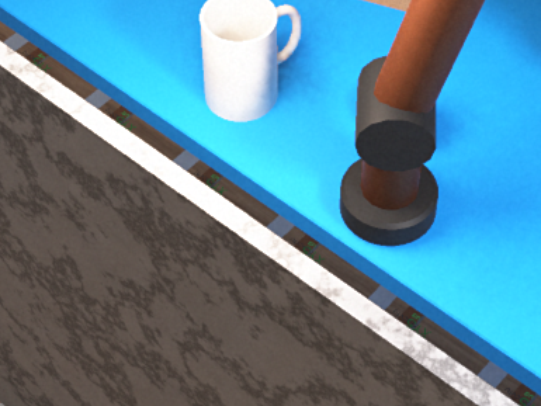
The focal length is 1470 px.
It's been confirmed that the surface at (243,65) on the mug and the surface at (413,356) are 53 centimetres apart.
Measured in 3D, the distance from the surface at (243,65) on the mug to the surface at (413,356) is 53 centimetres.
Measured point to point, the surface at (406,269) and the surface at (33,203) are 50.7 centimetres apart.
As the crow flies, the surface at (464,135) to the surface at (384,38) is 20.3 centimetres.
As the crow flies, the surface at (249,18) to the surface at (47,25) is 31.7 centimetres.
